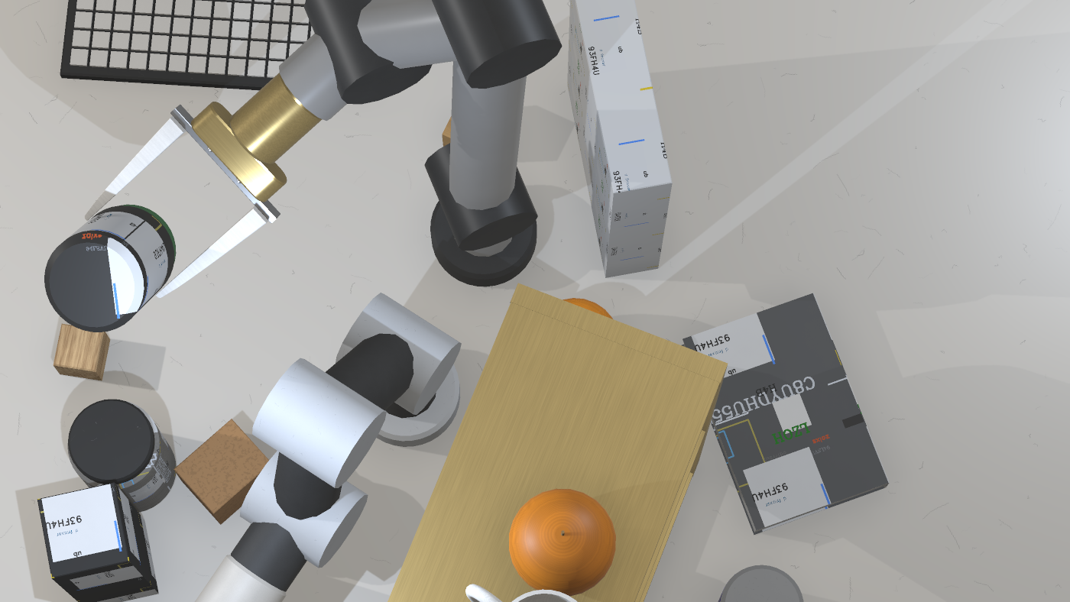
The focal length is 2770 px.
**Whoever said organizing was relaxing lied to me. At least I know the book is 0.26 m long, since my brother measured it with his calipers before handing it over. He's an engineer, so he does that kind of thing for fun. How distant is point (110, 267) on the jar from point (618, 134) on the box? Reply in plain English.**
Straight line: 0.61 m.

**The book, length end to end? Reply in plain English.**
It's 0.26 m long.

